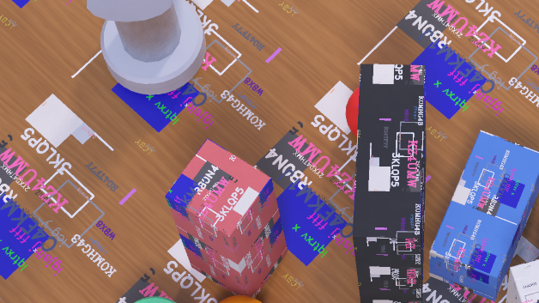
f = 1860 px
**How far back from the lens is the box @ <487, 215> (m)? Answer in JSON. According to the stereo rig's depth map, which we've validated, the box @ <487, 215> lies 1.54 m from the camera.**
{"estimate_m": 1.54}

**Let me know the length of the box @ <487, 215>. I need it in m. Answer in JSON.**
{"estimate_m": 0.13}

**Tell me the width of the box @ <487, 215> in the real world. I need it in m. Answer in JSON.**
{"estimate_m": 0.06}

